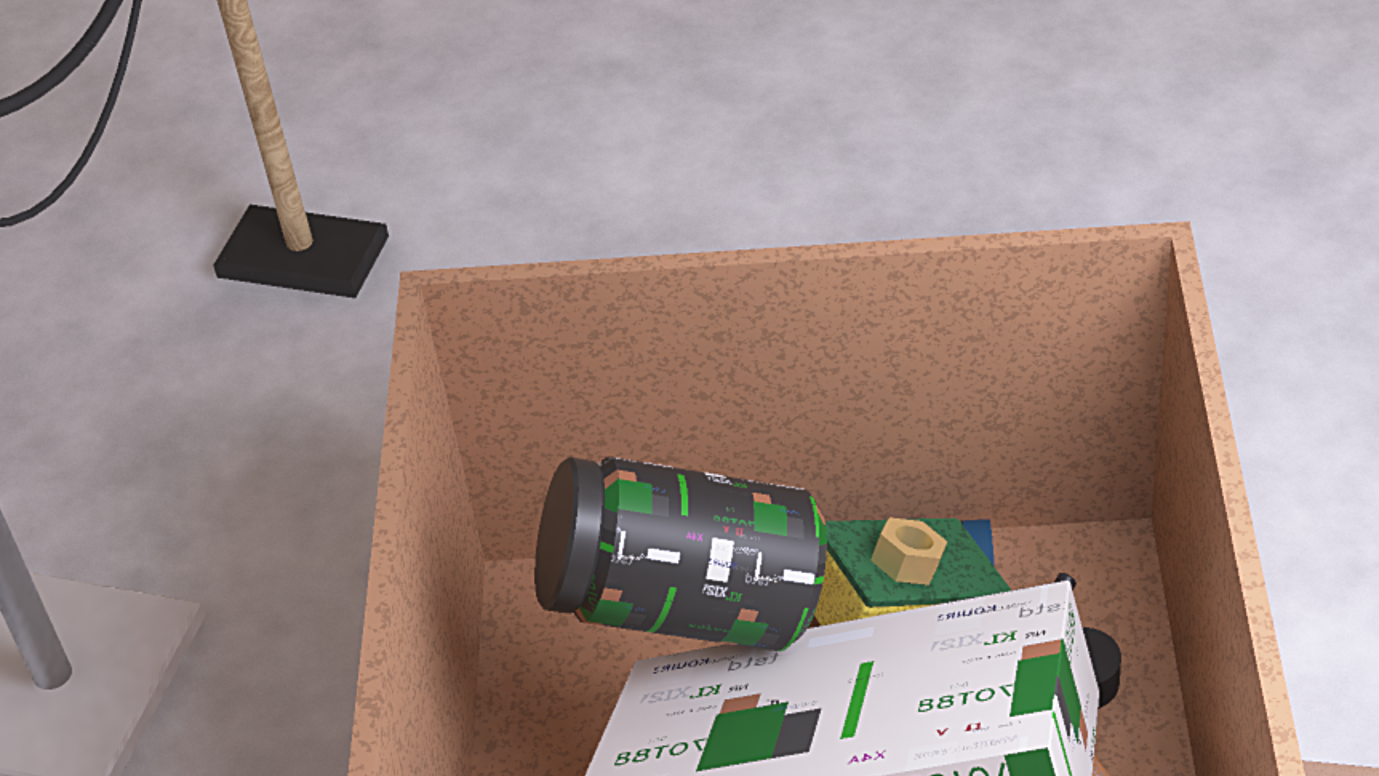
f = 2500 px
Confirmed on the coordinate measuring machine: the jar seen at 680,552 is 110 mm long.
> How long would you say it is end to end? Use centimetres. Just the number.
11
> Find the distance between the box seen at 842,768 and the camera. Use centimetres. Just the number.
88.7
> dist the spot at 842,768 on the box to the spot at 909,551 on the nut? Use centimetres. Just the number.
16.6
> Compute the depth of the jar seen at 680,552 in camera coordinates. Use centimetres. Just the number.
94
